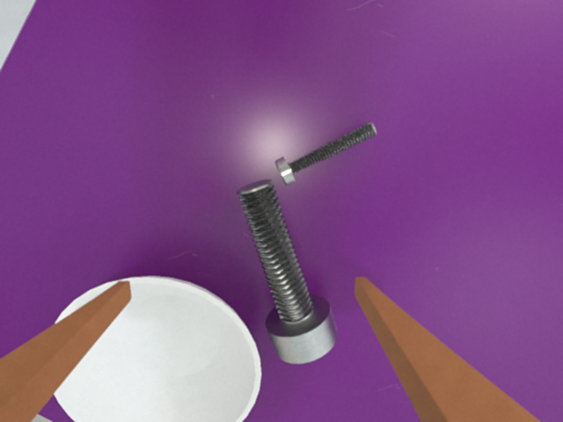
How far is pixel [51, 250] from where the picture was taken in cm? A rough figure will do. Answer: 19
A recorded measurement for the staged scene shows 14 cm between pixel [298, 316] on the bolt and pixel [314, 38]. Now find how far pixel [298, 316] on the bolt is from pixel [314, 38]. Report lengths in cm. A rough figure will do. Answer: 14
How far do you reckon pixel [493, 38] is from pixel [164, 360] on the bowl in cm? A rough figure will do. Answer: 25
